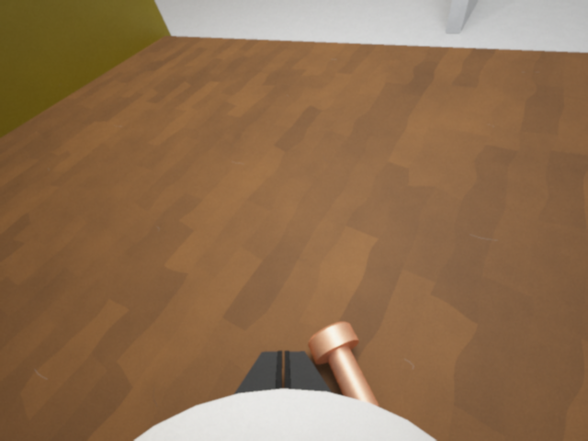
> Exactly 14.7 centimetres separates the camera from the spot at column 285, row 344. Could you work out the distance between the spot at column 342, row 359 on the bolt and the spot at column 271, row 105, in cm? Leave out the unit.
25.7
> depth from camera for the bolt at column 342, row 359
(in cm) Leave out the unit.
12.2
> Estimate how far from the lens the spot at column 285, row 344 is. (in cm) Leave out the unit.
14.7
